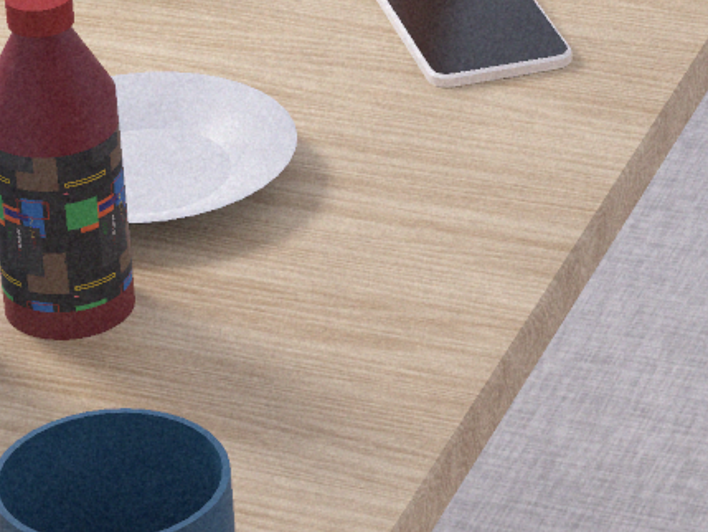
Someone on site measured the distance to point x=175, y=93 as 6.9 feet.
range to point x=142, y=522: 5.4 feet
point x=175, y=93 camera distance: 6.9 feet
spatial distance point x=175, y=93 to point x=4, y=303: 0.8 feet
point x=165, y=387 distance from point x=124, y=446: 0.7 feet
